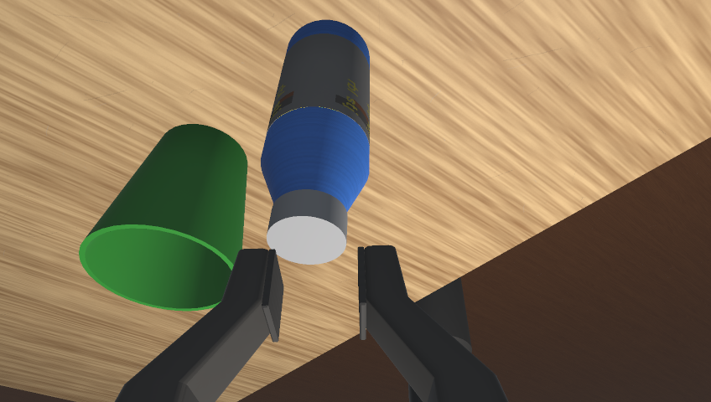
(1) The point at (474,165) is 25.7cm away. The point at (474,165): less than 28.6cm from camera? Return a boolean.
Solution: true
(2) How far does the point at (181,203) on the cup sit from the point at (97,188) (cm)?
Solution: approximately 11.9cm
